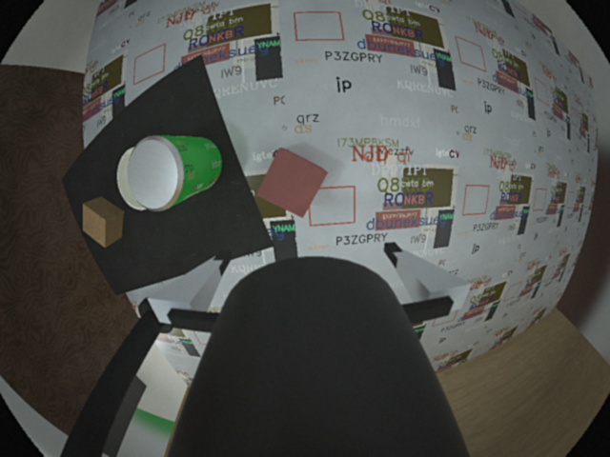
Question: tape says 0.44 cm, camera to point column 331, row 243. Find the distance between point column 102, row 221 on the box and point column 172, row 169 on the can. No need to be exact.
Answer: 22 cm.

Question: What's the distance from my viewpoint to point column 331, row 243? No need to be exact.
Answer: About 31 cm, going by the photo. Is 0.44 cm a typo?

